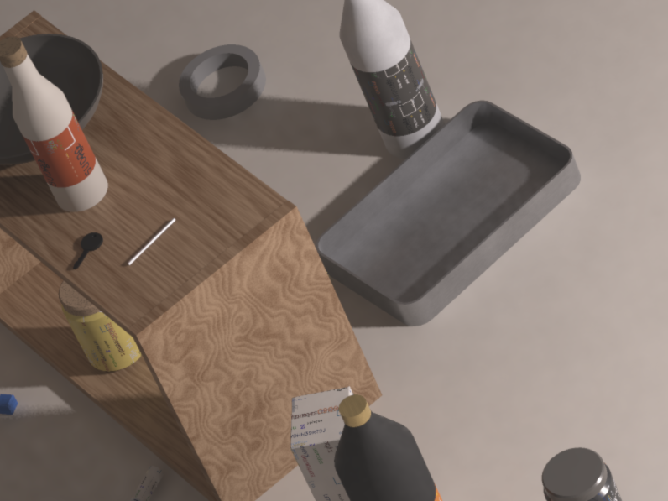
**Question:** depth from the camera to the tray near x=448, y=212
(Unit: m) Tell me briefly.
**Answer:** 4.62 m or so.

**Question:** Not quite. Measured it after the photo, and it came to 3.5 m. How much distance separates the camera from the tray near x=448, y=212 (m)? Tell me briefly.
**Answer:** 3.5 m.

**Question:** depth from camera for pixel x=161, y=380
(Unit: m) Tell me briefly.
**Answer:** 3.21 m.

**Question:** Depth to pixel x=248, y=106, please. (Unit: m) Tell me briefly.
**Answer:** It's 3.67 m away.

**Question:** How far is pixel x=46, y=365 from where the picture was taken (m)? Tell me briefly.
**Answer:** The camera is 3.53 m from pixel x=46, y=365.

